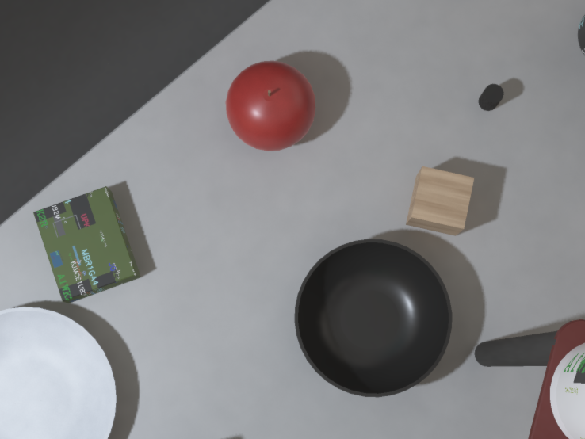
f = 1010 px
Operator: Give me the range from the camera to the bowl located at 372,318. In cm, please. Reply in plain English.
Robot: Along the camera's viewing axis, the bowl located at 372,318 is 89.3 cm out.
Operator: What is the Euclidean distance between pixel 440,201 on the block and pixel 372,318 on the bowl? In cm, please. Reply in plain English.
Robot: From pixel 440,201 on the block to pixel 372,318 on the bowl it is 12 cm.
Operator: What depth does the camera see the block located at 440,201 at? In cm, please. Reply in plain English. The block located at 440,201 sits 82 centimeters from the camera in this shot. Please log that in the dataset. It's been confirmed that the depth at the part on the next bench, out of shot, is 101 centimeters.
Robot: The camera sees the block located at 440,201 at a depth of 82 cm.
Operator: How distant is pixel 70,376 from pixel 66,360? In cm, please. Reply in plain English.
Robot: Measured in 3D, the distance from pixel 66,360 to pixel 70,376 is 1.3 cm.
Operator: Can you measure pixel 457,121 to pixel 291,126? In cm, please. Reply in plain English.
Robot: Measured in 3D, the distance from pixel 457,121 to pixel 291,126 is 15.6 cm.
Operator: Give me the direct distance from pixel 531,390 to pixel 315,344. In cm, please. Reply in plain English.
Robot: Measured in 3D, the distance from pixel 531,390 to pixel 315,344 is 18.4 cm.
